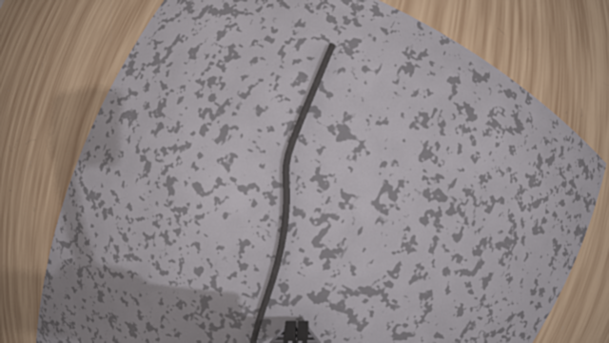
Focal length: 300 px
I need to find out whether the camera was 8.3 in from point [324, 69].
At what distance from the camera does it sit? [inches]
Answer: ~6.2 in.
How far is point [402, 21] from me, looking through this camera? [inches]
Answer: ~6.3 in.
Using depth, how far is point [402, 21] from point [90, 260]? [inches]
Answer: ~10.1 in.
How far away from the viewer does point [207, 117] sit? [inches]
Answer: ~6.5 in.
